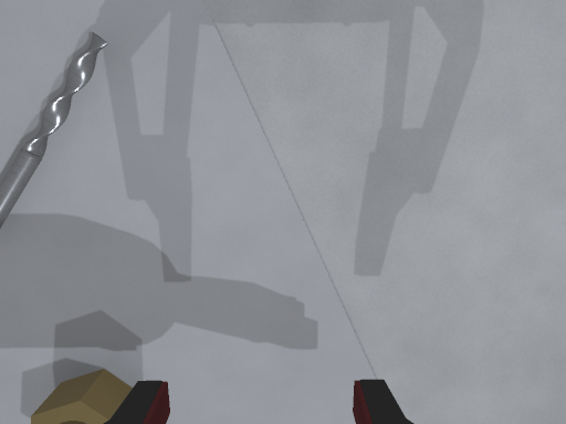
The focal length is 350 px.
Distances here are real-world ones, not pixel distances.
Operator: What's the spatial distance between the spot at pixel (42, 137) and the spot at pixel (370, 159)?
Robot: ~129mm
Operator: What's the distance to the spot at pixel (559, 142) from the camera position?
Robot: ~142mm
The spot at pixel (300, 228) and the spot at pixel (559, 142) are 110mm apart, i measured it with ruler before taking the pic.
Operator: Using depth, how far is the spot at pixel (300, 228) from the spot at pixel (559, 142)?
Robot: 110mm
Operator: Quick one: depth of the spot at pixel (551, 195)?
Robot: ~144mm
